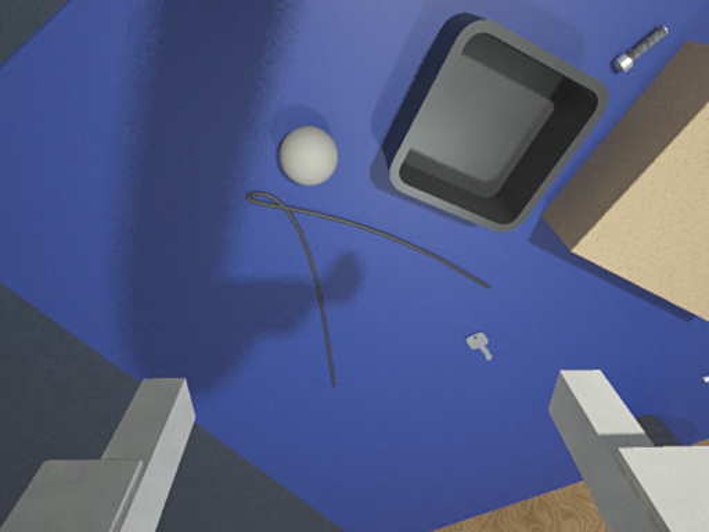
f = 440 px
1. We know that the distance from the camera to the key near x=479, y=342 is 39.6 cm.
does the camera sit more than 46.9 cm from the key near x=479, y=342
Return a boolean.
False
